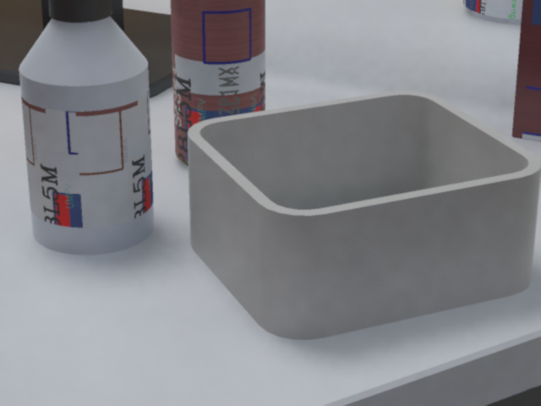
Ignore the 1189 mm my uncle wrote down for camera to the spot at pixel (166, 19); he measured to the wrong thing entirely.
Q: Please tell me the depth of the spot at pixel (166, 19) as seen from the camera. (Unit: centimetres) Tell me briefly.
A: Approximately 100.3 cm.
